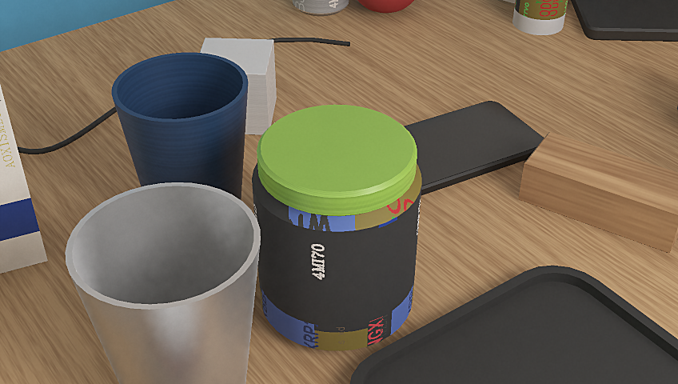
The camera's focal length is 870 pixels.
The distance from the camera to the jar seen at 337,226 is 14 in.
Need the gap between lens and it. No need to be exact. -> 14 in
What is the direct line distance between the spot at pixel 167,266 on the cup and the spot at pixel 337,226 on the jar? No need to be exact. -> ~3 in
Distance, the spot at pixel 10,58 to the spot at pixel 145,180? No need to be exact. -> ~10 in
